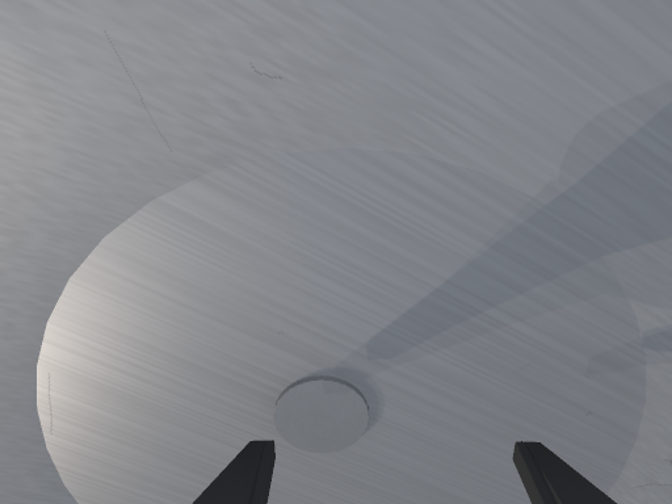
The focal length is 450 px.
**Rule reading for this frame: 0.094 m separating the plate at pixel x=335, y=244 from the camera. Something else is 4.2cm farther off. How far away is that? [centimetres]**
Going by the figure you gave, it's 13.6cm.

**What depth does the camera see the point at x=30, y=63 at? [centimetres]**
7.2cm.

